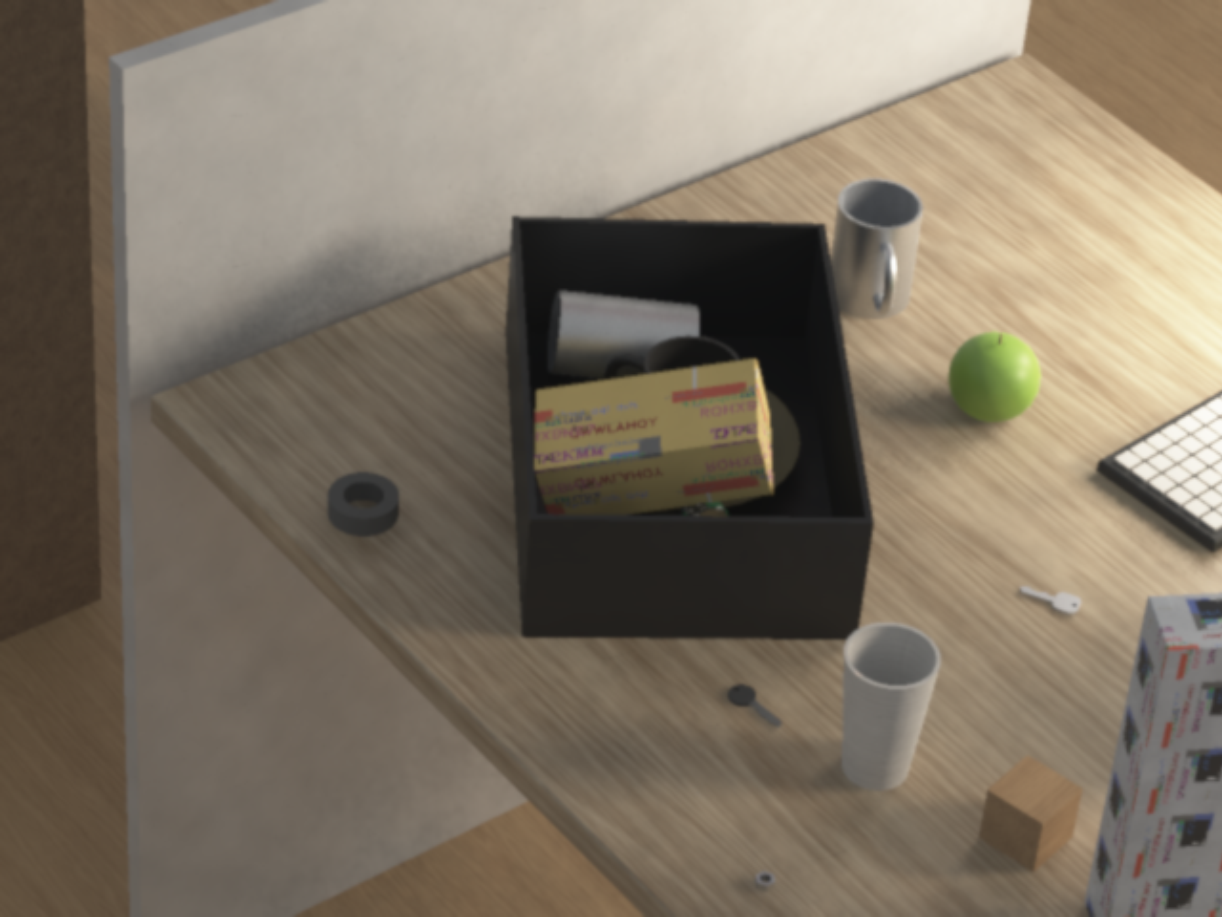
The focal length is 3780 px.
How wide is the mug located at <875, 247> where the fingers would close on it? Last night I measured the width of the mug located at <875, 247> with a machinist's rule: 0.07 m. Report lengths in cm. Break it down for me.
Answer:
Real size ≈ 7.0 cm, as given
Answer: 7.0 cm
